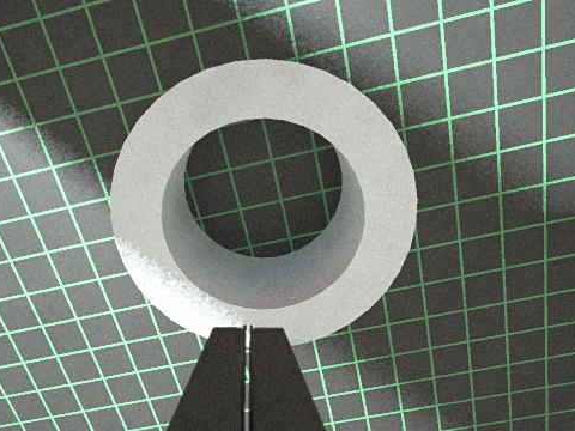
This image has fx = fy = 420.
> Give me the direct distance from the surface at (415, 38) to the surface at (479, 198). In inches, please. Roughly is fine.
About 3 inches
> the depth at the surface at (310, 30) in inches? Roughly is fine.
About 7 inches
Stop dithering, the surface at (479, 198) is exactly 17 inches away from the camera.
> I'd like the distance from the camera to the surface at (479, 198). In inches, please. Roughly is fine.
17 inches
